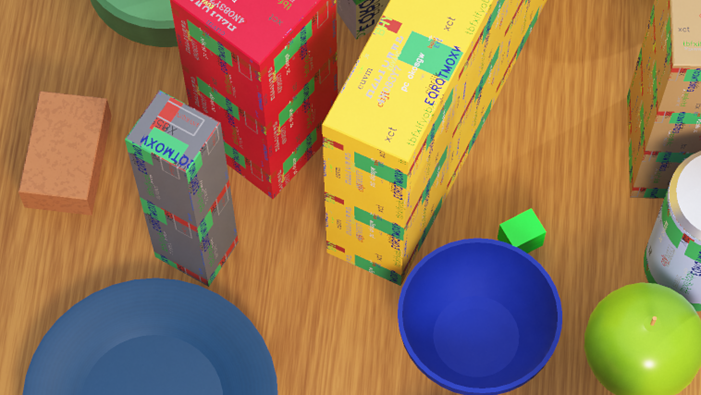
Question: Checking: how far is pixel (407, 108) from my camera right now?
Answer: 111.2 cm.

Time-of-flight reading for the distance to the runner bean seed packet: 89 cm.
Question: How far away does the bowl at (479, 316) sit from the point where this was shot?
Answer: 126.8 cm.

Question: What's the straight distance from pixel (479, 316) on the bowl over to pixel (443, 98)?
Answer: 20.3 cm.

